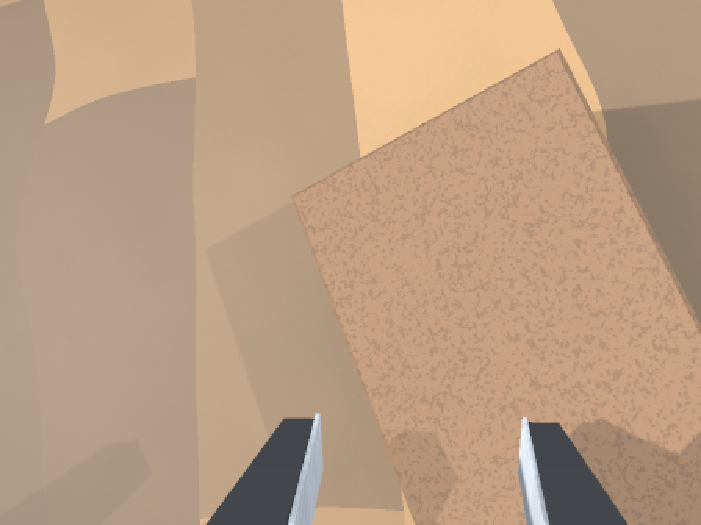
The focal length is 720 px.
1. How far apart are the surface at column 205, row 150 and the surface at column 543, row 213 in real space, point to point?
approximately 4.1 inches
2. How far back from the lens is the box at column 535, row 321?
approximately 4.6 inches
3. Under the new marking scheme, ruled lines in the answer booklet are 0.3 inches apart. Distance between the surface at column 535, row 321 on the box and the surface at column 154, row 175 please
approximately 4.8 inches
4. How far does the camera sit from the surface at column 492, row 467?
approximately 4.6 inches
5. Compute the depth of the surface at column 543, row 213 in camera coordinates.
approximately 4.7 inches
